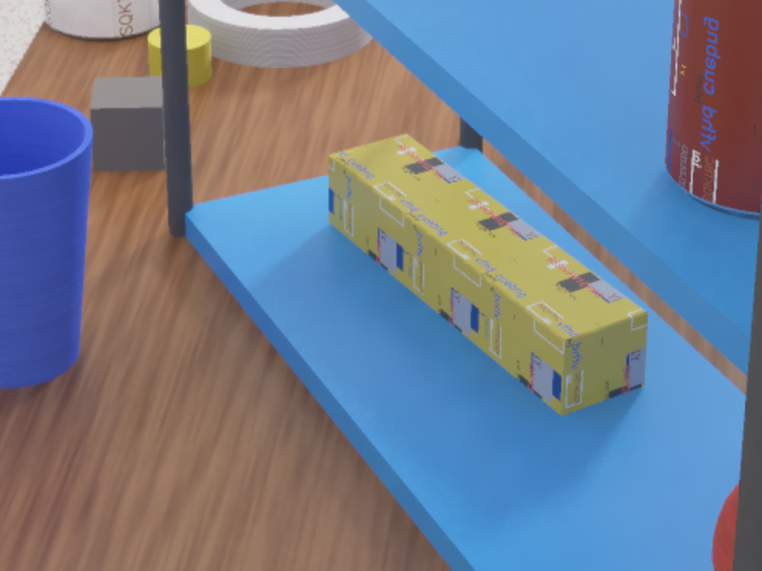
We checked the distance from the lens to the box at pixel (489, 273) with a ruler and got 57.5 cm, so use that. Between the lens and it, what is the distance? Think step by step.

Distance = 57.5 cm (your figure)
There's nothing to calculate: the depth is 57.5 cm.
